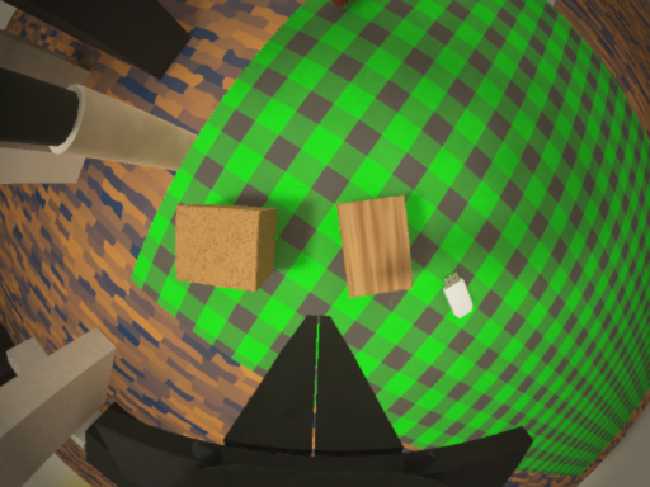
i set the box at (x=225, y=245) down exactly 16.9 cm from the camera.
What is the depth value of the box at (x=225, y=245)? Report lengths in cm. 16.9 cm
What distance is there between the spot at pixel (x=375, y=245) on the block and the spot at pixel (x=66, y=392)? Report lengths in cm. 140 cm
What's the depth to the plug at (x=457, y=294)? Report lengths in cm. 22.2 cm
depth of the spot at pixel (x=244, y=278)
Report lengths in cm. 17.2 cm
